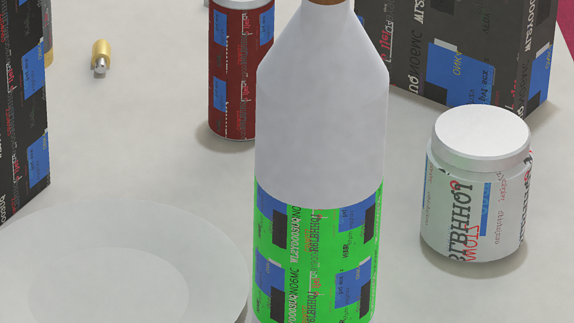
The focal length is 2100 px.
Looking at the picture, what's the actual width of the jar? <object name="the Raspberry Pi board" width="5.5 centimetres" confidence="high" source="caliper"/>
8 centimetres.
